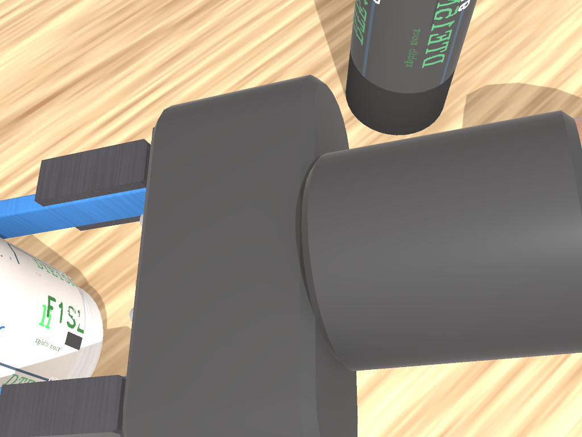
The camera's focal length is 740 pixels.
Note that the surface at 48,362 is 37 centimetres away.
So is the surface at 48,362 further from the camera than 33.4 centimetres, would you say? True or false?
True.
